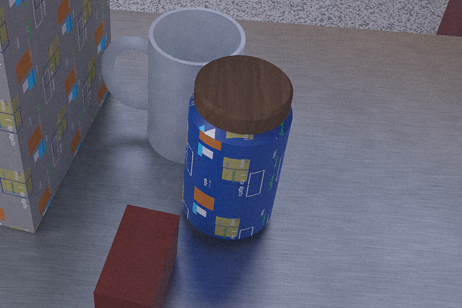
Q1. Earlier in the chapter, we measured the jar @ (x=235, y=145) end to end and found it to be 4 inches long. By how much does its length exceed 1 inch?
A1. 3 inches

